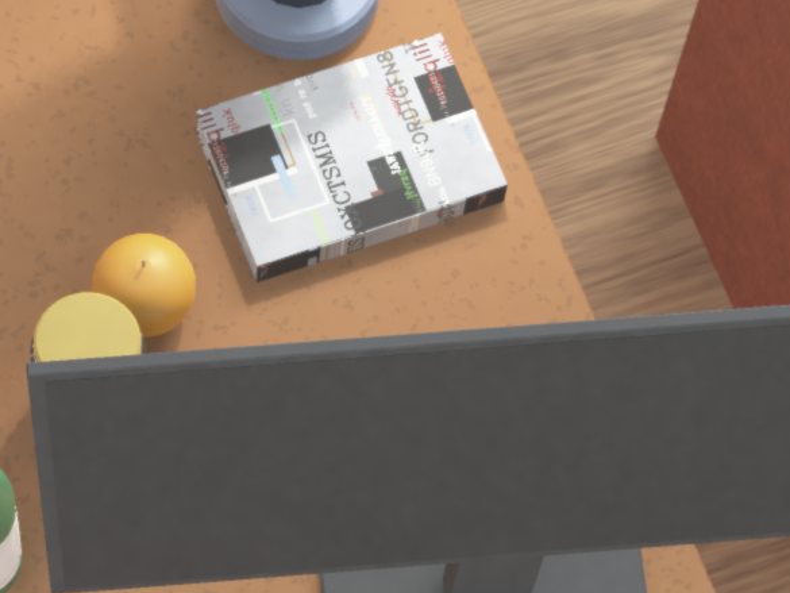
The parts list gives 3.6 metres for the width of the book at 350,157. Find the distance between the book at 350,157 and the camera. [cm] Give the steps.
3.6 metres can't be right, so I'll go by the picture.
Real size ≈ 13.5 cm
Edges: (322, 71), (378, 241)
Size in pixels = √((378 − 322)² + (241 − 71)²) = 179 px
Focal length ≈ 3130 px
Depth = focal length × real size / size in pixels = 3130 × 13.5 / 179 = 236.1 cm
